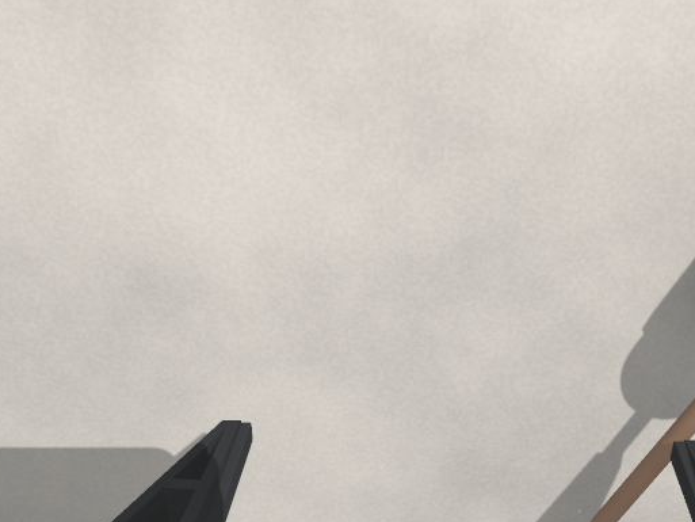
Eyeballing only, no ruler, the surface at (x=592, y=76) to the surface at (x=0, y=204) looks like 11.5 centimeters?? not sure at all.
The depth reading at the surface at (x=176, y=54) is 12.4 centimeters.
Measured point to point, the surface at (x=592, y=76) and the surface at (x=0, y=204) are 9.9 centimeters apart.
